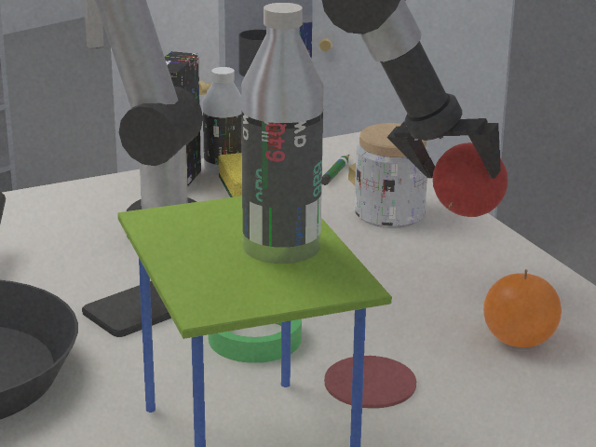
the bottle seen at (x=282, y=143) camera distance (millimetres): 991
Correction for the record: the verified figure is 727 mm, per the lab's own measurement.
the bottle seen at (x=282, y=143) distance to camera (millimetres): 727
